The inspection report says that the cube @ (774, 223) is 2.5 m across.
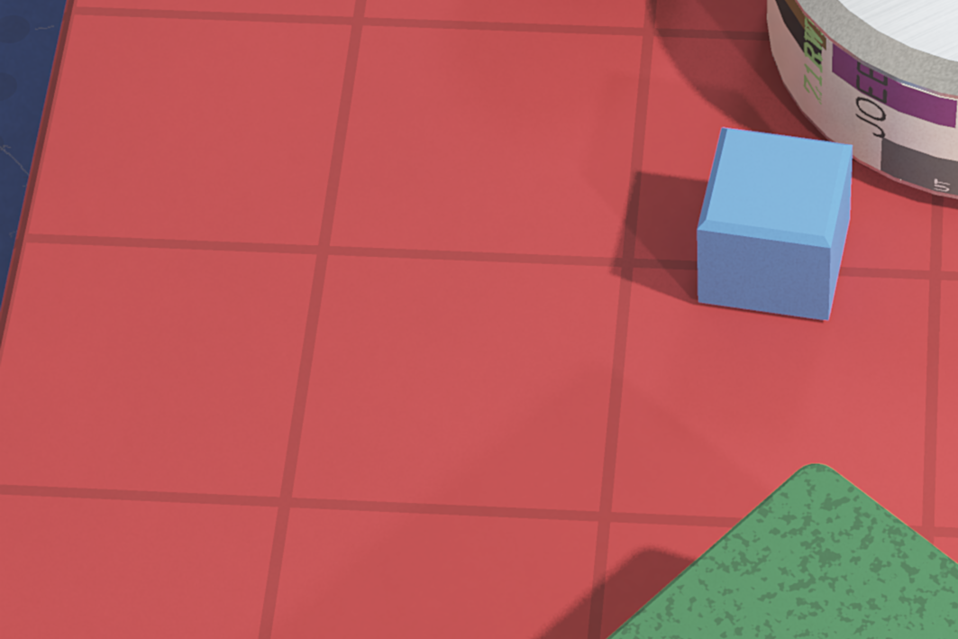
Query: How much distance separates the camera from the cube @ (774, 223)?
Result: 62.8 cm.
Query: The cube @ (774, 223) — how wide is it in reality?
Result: Roughly 2.5 cm. The 2.5 m figure must have the wrong number or unit.
